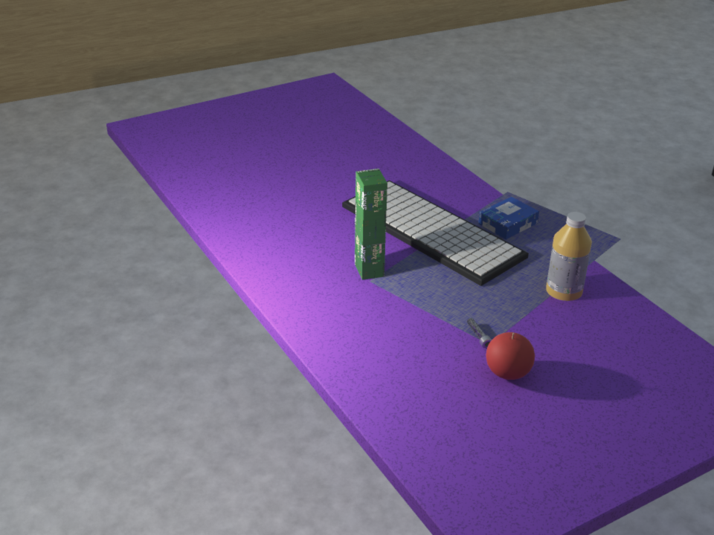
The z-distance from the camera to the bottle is 5.2 ft.
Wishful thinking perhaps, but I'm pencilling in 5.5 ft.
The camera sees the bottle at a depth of 5.2 ft.
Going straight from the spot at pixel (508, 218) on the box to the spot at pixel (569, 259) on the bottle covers 0.8 ft.
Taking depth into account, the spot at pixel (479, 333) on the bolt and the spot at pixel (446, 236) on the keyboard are 0.9 ft apart.
